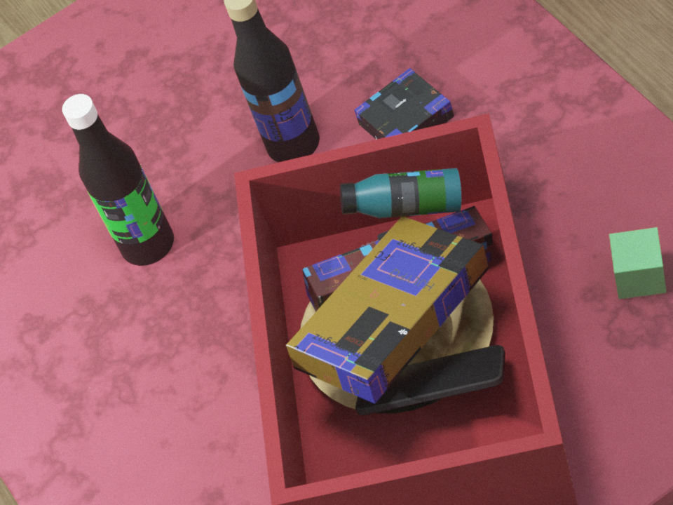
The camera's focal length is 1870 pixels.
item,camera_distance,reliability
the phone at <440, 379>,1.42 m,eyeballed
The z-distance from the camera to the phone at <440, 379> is 1.76 m.
